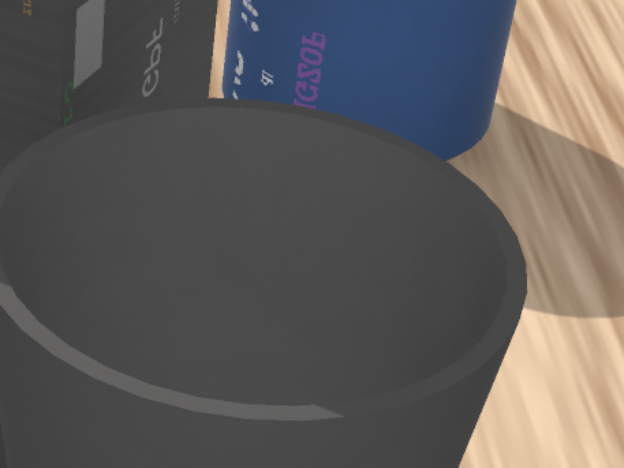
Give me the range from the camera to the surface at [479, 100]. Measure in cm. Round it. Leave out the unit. 48
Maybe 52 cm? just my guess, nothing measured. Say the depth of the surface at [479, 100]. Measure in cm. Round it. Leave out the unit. 48
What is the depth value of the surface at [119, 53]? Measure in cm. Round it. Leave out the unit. 31
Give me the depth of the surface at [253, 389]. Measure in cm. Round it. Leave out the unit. 32
